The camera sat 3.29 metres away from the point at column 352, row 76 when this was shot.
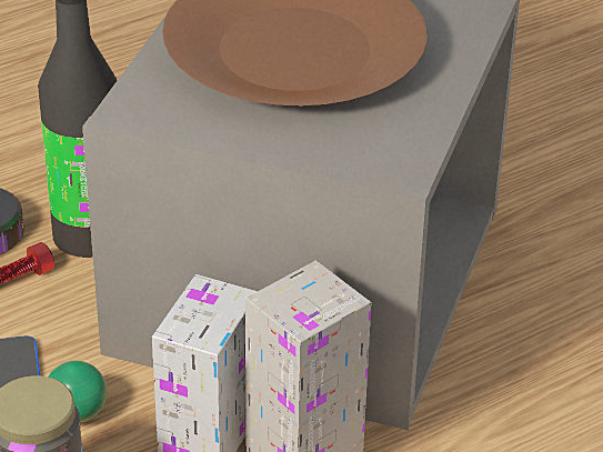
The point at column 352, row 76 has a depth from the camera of 3.29 metres.
